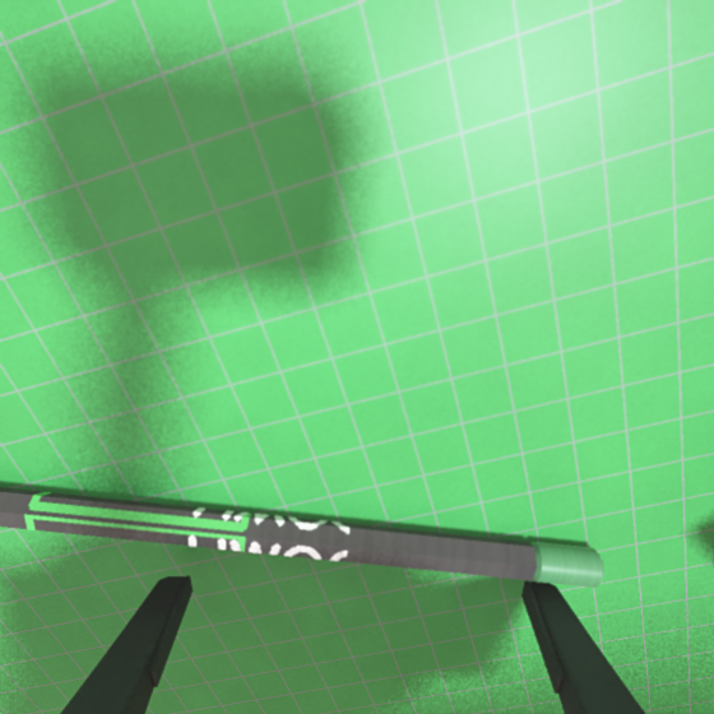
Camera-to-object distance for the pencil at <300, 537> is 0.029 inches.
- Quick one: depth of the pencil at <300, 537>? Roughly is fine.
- Roughly 4 inches. The 0.029 inches figure must have the wrong number or unit.
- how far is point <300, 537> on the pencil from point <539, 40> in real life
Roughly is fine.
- 4 inches.
